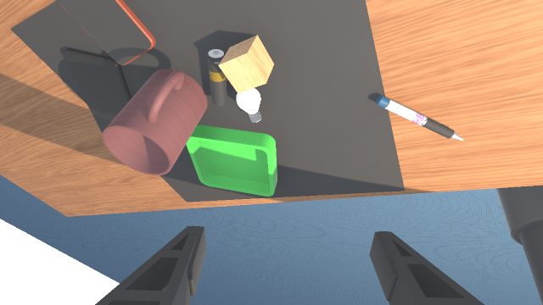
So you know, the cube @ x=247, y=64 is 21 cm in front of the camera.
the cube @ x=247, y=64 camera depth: 21 cm
